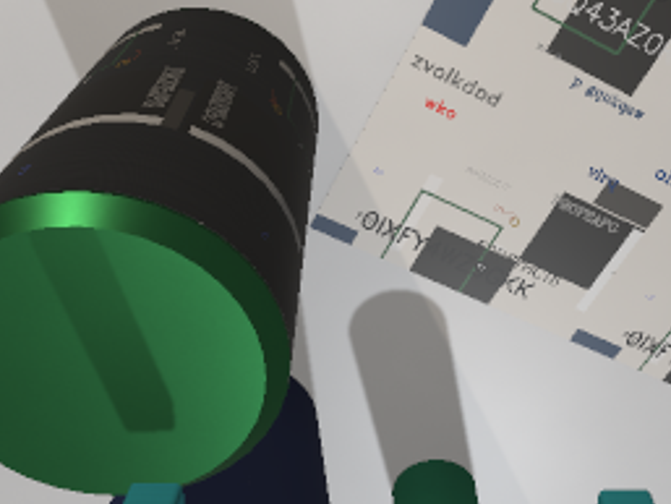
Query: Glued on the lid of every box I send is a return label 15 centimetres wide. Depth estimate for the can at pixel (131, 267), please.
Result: 14 centimetres
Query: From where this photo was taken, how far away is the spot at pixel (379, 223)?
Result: 27.4 centimetres
